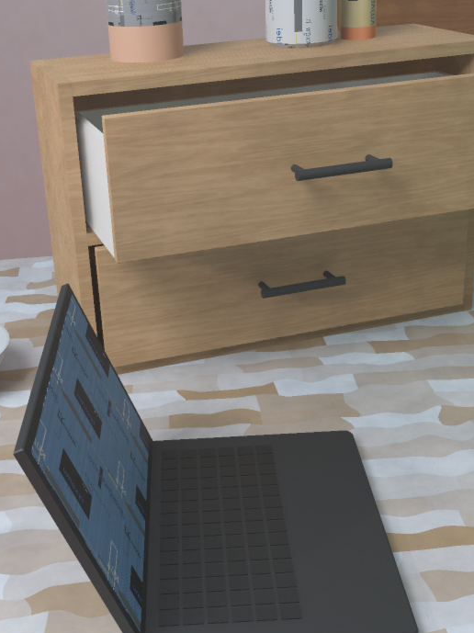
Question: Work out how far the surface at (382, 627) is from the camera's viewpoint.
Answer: Estimated at 739 mm.

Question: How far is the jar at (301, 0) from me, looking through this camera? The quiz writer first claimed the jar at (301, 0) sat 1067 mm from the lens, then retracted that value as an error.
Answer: Looks like 1166 mm.

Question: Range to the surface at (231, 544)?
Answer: Depth: 839 mm.

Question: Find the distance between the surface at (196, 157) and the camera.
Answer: About 992 mm.

